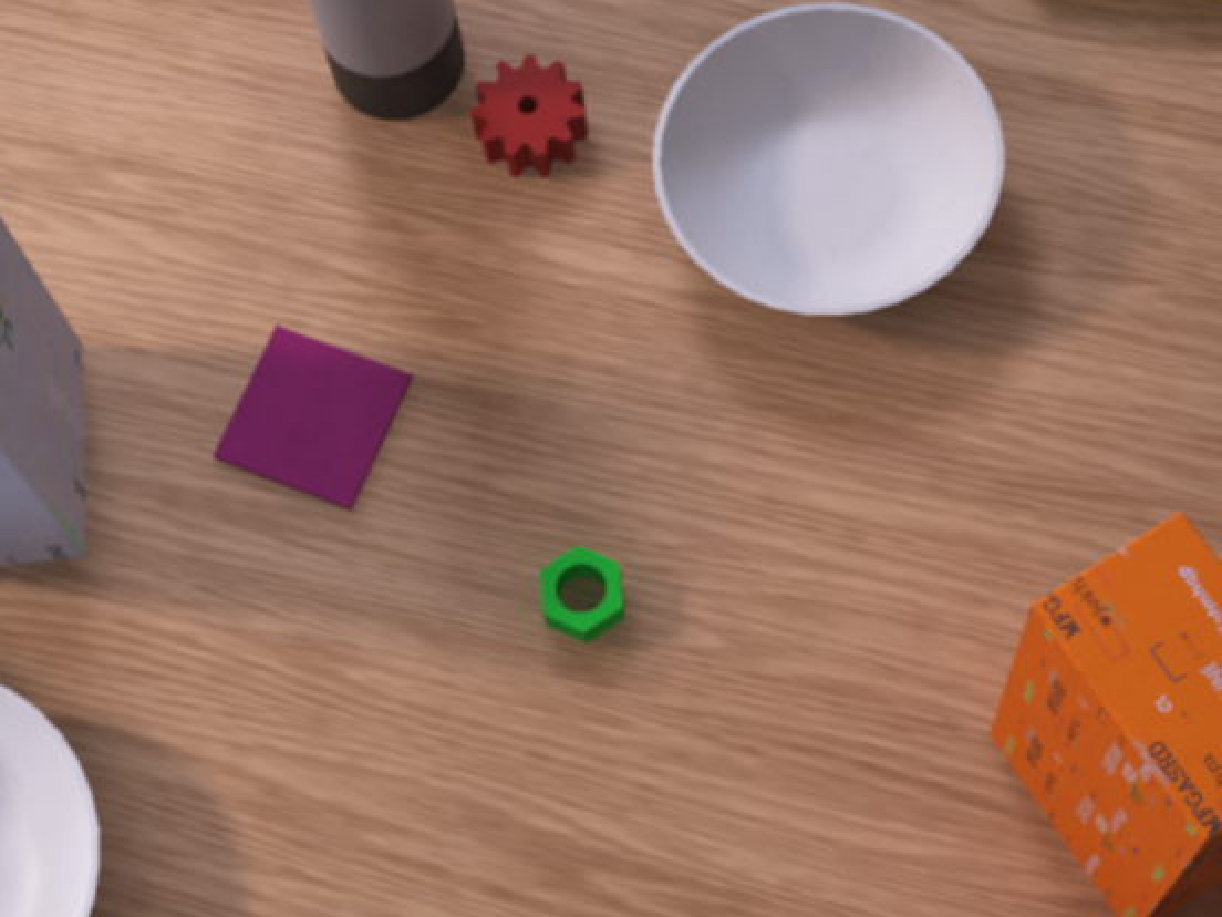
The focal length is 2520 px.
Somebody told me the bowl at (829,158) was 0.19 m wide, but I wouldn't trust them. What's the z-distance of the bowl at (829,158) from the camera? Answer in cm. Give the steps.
Real span: about 14.3 cm
Opposite edges: (654, 158), (1001, 158)
Span in the image = 1001 - 654 = 347 px
Distance = focal length * real span / span in the image = 2520 * 14.3 / 347 = 103.9 cm
